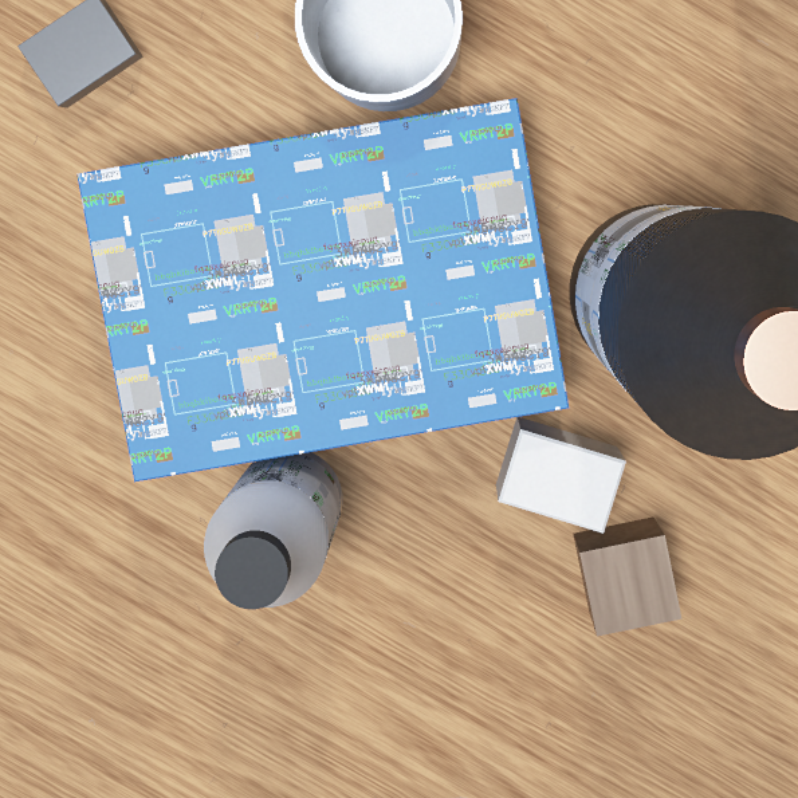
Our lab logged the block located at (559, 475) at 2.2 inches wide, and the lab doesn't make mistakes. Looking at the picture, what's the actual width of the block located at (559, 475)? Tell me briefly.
2.2 inches wide.
